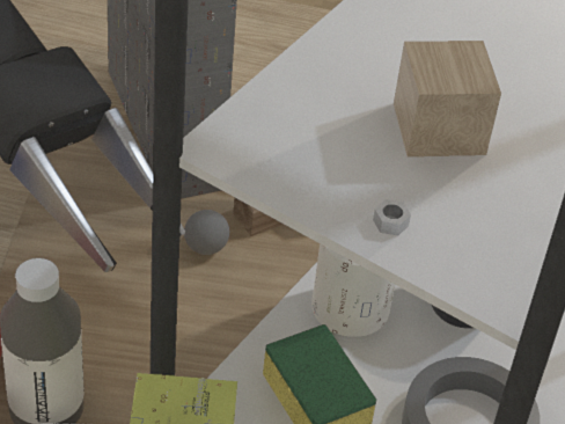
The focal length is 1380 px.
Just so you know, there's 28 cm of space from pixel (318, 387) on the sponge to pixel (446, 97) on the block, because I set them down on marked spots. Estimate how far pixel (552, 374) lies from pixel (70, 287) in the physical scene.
about 37.5 cm
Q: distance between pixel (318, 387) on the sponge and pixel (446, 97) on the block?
28 cm
